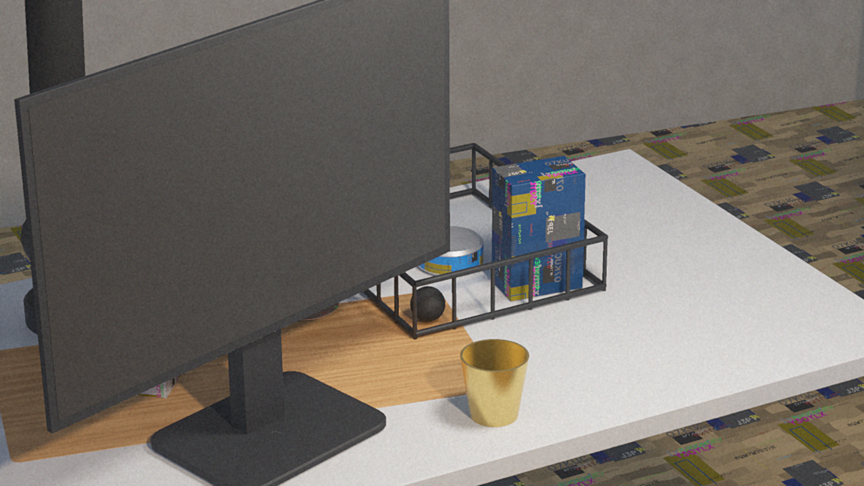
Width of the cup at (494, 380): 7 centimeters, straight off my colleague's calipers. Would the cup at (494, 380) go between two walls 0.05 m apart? Nope
